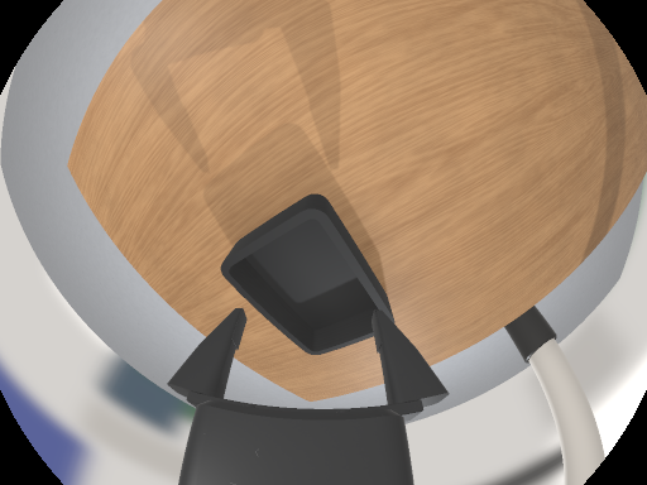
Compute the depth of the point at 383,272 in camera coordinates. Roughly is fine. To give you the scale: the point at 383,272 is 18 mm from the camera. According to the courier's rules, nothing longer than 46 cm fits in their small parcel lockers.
Roughly 18 cm. The 18 mm figure must have the wrong number or unit.

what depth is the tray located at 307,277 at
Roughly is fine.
About 18 cm from the camera.

